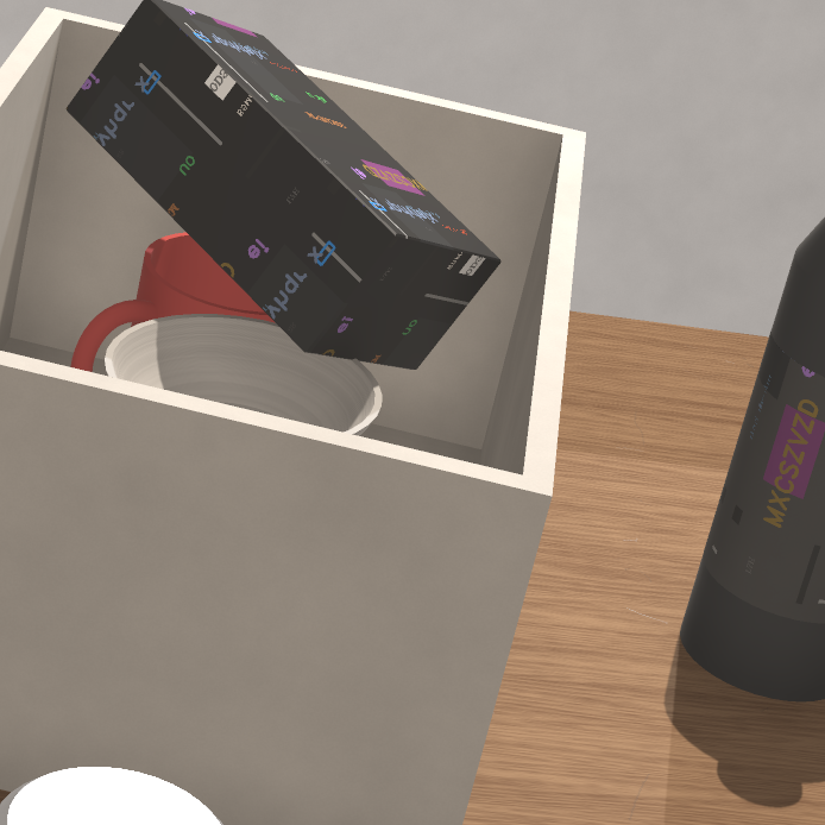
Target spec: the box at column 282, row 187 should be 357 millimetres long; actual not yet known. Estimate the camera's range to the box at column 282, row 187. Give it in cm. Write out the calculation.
Physical size ≈ 18.9 cm
Opposite edges: (117, 36), (439, 340)
Apparent size = √((439 - 117)² + (340 - 36)²) = 443 px
Focal length ≈ 2700 px
Distance from the camera = focal length · physical size / apparent size = 2700 · 18.9 / 443 = 115.2 cm
